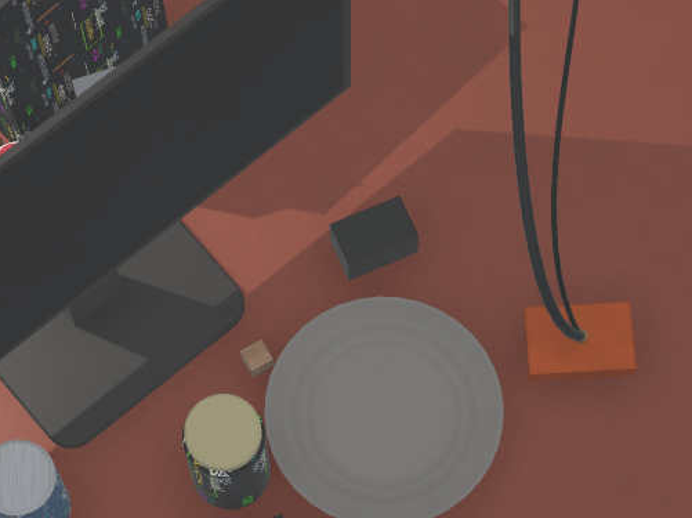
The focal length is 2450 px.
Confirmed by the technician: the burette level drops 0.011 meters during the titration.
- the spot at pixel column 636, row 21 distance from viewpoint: 2.34 meters
